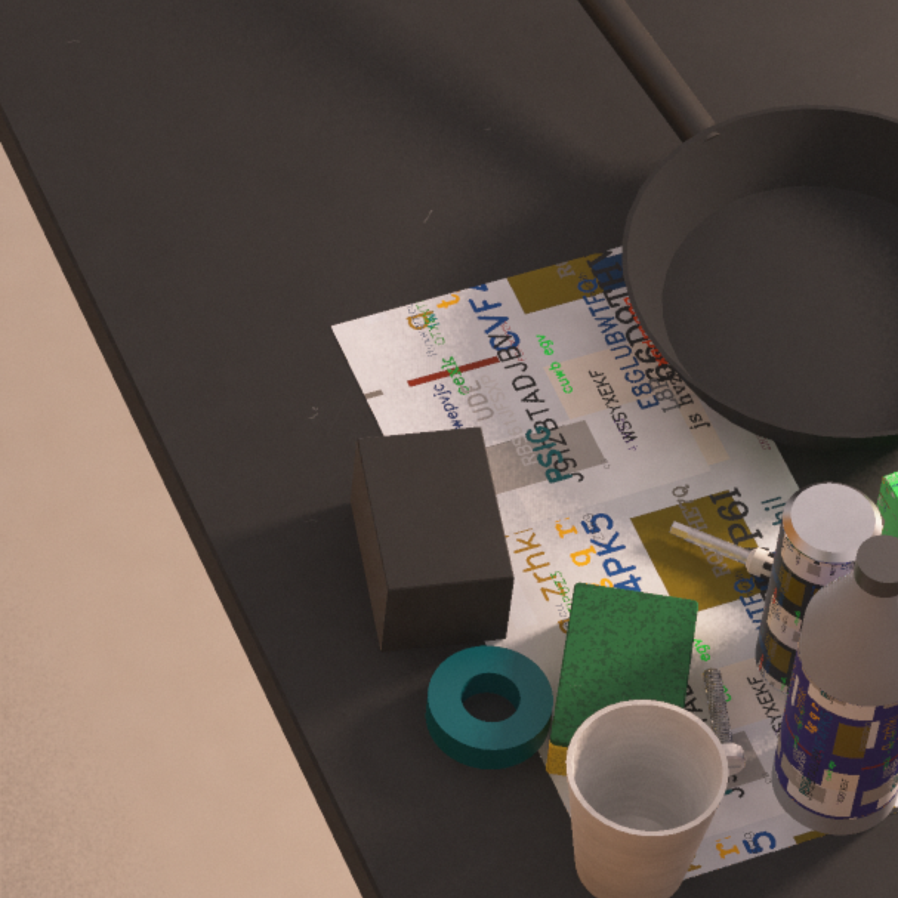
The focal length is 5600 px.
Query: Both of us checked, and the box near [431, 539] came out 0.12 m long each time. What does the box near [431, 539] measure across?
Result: 0.08 m
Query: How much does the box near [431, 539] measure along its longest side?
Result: It's 0.12 m, as stated.
